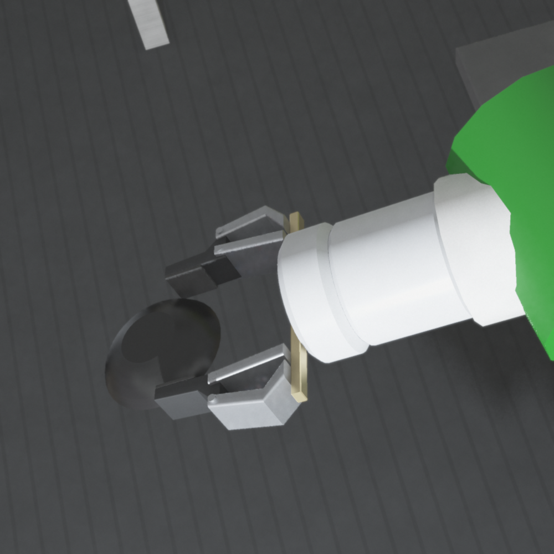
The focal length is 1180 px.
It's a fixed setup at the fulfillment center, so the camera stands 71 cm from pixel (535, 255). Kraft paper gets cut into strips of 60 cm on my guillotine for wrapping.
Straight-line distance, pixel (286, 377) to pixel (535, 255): 18 cm.
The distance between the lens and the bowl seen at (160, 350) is 84 cm.
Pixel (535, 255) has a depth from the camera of 71 cm.
